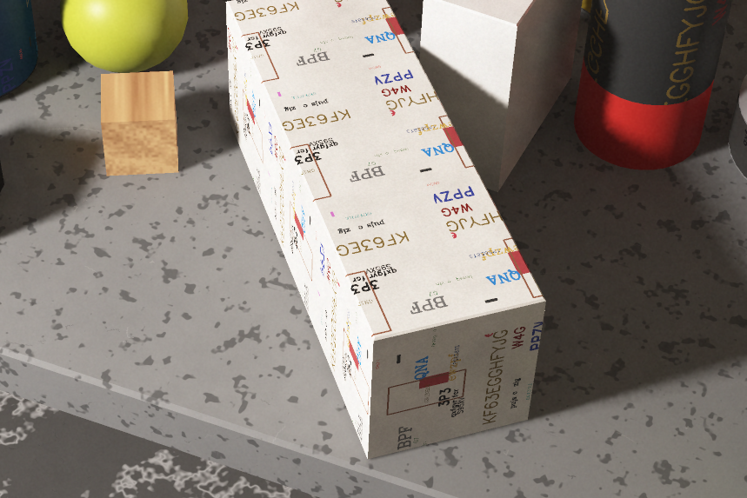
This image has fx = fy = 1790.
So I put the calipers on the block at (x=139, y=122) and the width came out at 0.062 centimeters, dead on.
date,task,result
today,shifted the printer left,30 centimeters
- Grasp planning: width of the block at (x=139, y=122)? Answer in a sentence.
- That 0.062 centimeters doesn't fit this picture. I'd estimate 3.3 centimeters.
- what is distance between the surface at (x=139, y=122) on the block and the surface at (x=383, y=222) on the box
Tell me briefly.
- Somewhere around 15.2 centimeters.
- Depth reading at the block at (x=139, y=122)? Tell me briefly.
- Estimated at 79.5 centimeters.
